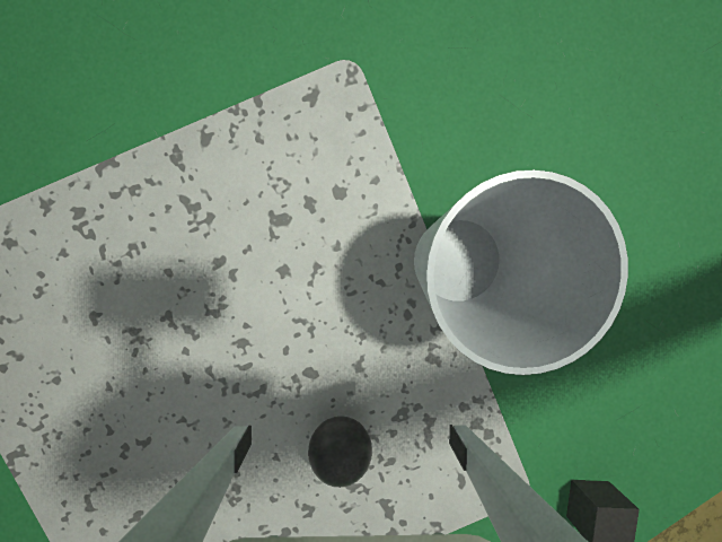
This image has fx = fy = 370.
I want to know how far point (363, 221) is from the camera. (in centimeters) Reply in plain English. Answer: 26 centimeters.
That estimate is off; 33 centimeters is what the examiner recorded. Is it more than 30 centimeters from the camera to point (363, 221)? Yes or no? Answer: yes
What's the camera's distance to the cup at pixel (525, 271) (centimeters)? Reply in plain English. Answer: The camera is 29 centimeters from the cup at pixel (525, 271).
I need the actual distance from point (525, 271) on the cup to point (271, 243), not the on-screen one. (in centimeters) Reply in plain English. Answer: 21 centimeters
